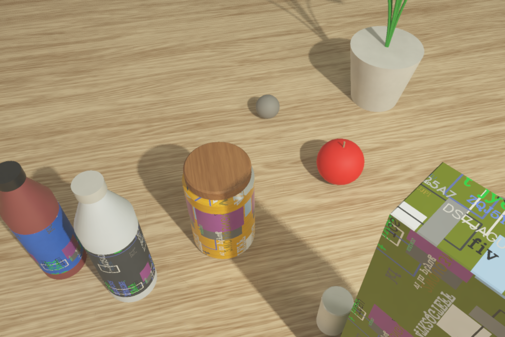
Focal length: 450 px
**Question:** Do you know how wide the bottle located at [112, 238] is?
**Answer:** About 0.059 metres

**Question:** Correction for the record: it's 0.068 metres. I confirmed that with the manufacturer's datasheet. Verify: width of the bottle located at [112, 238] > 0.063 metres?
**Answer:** Yes

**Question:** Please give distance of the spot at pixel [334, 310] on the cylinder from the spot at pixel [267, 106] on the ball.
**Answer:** About 0.412 metres

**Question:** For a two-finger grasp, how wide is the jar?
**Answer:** About 0.09 metres

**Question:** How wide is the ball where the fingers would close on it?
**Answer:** About 0.044 metres

